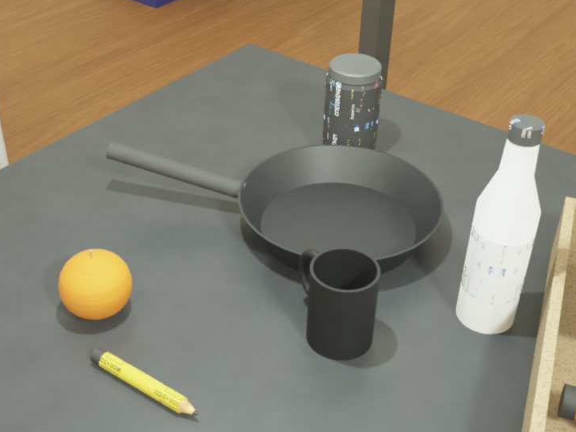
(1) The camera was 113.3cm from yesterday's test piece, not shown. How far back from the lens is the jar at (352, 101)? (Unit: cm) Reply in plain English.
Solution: Looks like 103.2cm.
